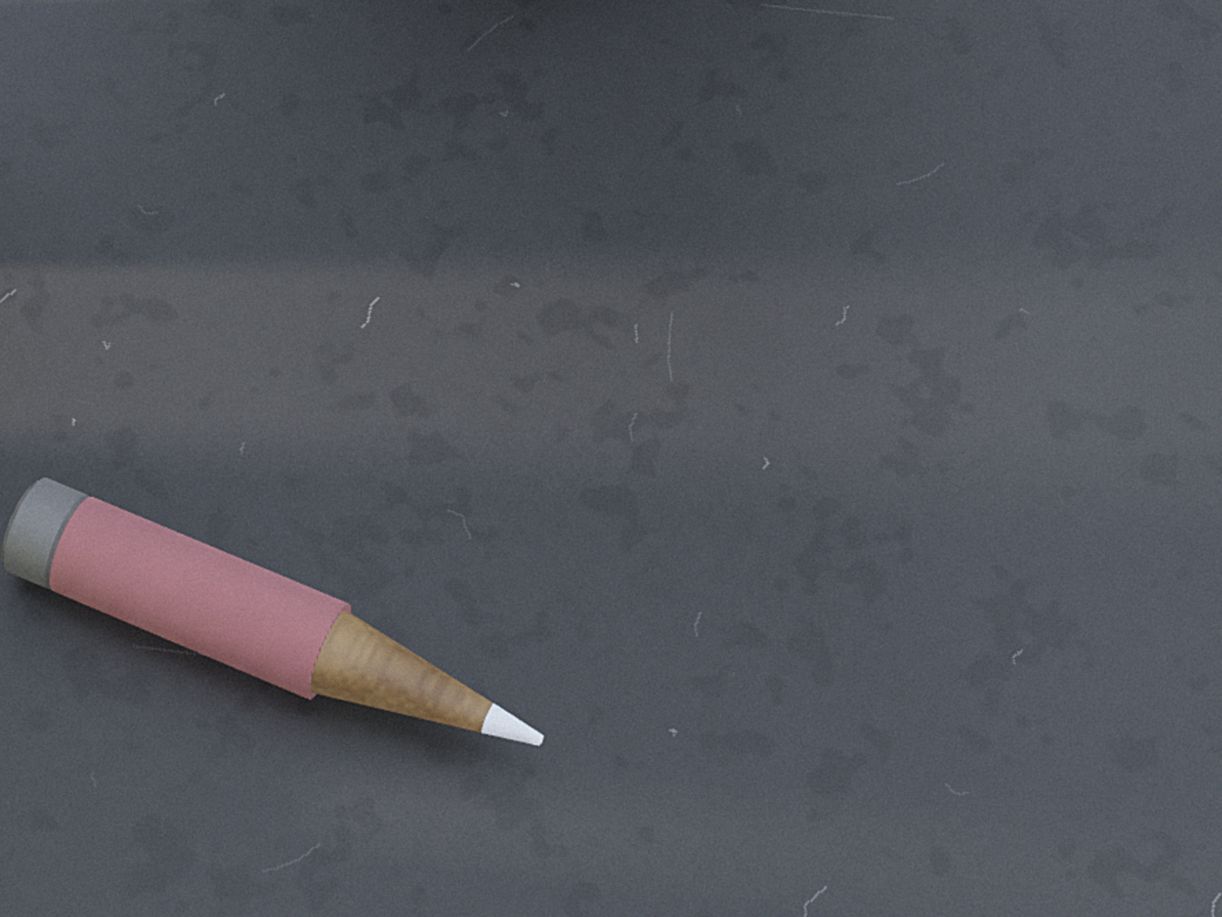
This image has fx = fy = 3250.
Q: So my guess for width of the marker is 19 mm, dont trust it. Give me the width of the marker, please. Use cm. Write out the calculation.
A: Distance: about 57.8 cm
Edge pixels: (256, 676), (296, 583)
Span in pixels = sqrt((296 - 256)^2 + (676 - 583)^2) = 101 px
True span = distance * span in pixels / focal length = 57.8 * 101 / 3250 = 1.8 cm
